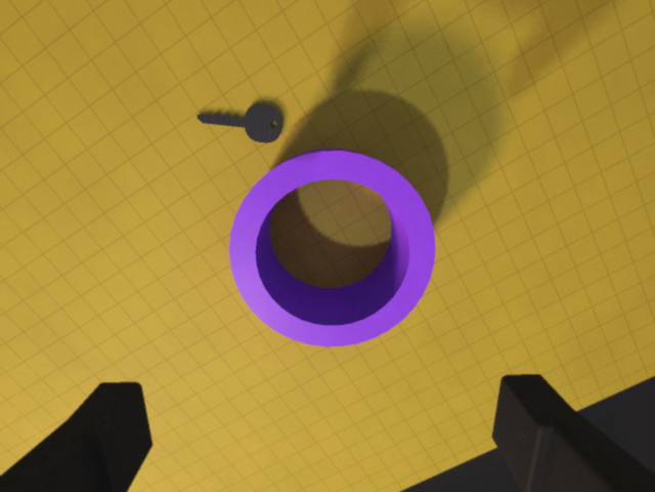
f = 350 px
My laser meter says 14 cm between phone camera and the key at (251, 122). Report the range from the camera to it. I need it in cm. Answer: 14 cm
